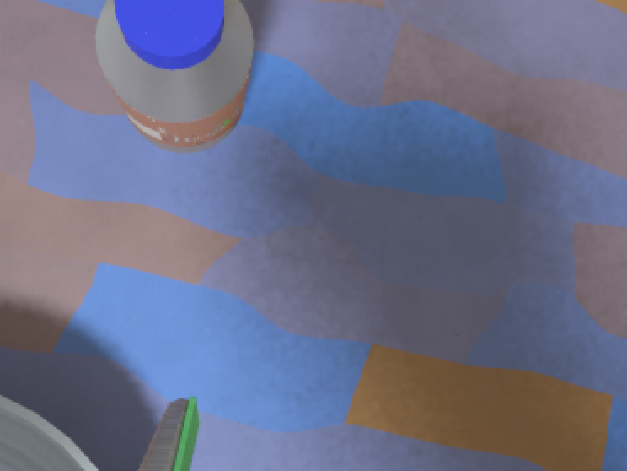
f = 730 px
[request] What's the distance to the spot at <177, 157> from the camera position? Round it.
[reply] 30 cm
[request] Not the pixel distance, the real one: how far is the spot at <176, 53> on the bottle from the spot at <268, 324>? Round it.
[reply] 13 cm
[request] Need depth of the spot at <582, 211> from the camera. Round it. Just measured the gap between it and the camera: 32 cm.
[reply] 32 cm
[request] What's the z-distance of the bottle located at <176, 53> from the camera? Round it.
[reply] 20 cm
